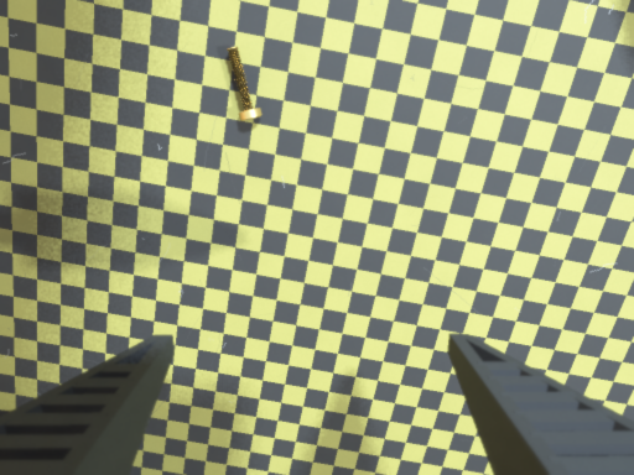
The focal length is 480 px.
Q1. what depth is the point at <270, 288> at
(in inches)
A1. 7.4

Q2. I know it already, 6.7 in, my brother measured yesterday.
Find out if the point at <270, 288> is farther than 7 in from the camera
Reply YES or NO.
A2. NO

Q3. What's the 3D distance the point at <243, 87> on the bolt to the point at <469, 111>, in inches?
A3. 2.7

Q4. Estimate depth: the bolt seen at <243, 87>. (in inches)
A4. 5.7

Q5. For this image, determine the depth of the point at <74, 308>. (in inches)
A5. 6.9

